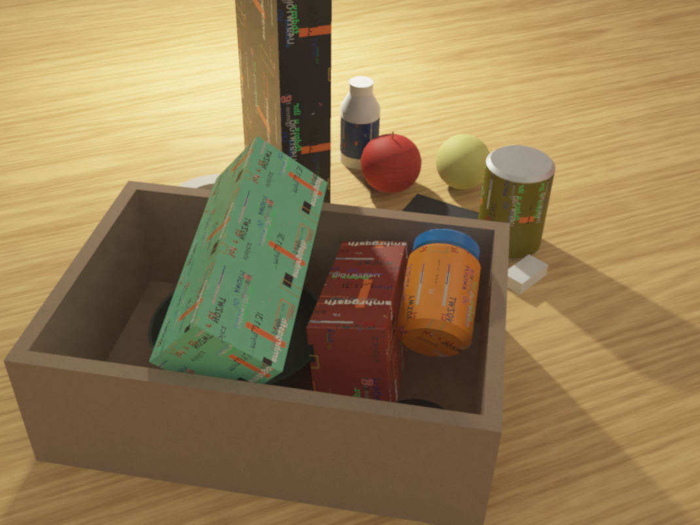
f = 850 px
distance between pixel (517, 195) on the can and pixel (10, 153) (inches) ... 26.2
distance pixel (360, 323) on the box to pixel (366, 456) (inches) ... 4
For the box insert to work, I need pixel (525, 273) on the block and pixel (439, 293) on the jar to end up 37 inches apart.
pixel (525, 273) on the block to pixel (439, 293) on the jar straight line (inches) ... 9.3
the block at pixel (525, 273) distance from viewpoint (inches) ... 36
